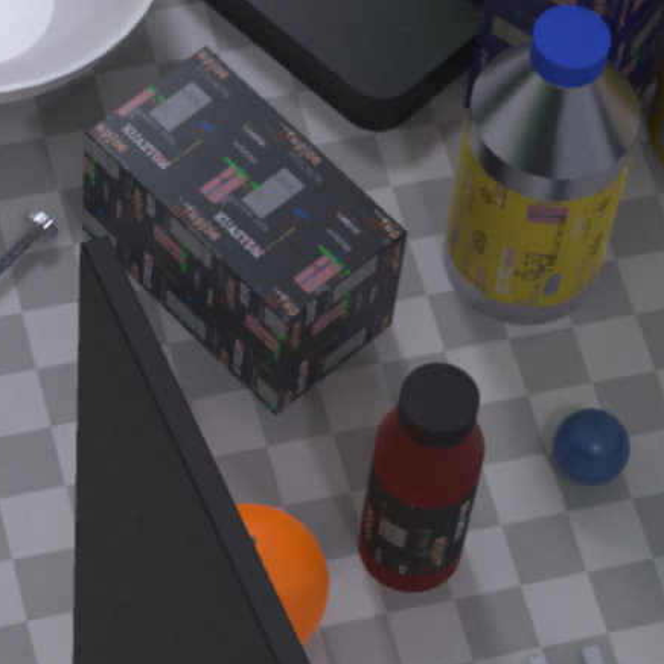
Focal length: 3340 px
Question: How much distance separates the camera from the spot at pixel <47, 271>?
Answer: 1.4 m

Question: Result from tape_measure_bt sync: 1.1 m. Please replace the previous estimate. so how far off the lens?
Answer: 1.1 m

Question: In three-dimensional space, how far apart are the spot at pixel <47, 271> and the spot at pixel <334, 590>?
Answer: 0.15 m

